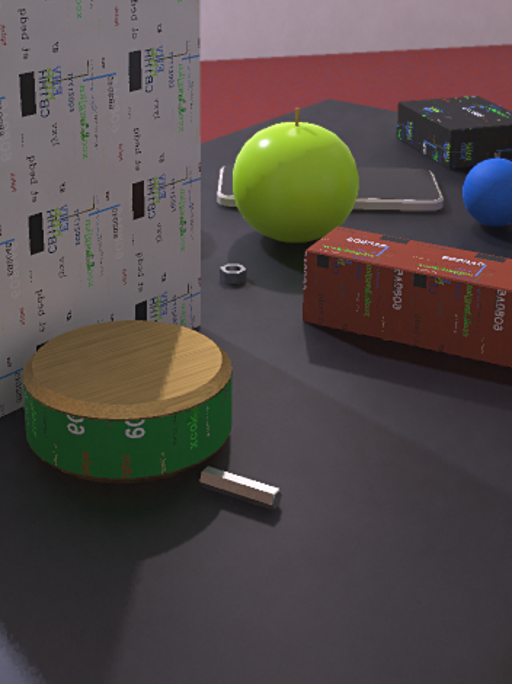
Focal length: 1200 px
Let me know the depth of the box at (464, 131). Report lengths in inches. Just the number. 33.3
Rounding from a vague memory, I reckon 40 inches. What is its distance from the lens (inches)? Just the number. 33.3
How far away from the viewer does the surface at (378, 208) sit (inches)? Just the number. 30.2
